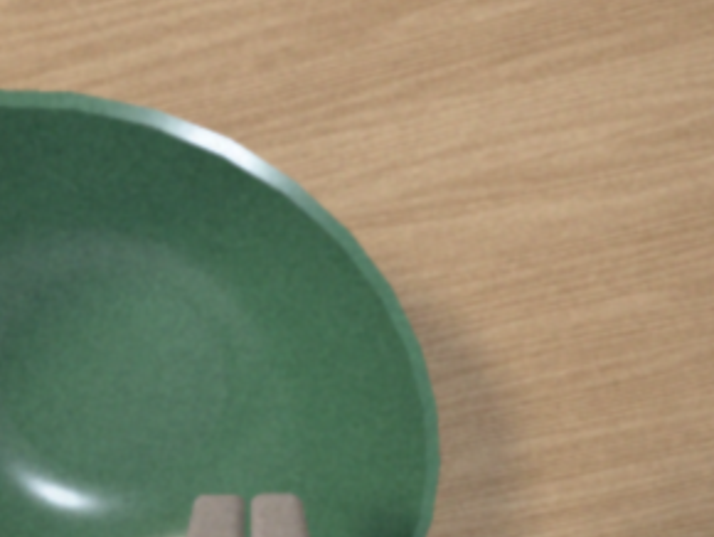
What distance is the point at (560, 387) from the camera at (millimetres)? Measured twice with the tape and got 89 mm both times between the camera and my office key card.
202
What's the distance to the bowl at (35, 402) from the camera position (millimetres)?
167
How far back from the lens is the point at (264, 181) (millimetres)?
113
